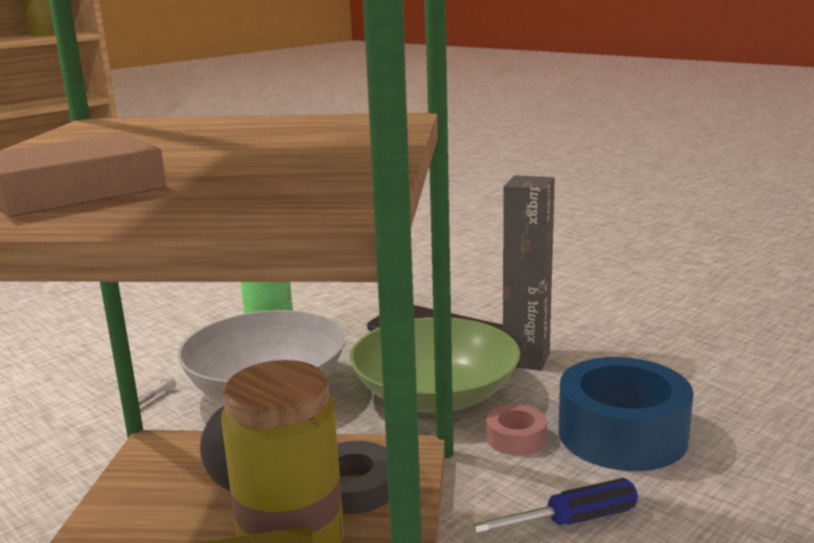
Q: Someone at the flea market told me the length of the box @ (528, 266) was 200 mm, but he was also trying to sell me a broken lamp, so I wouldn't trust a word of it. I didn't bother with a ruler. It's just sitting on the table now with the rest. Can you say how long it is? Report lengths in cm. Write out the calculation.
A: Depth ≈ 81.5 cm
Opposite edges: (524, 368), (529, 175)
Span in pixels = sqrt((529 - 524)^2 + (368 - 175)^2) = 193 px
Focal length ≈ 830 px
Real span = depth * span in pixels / focal length = 81.5 * 193 / 830 = 19.0 cm
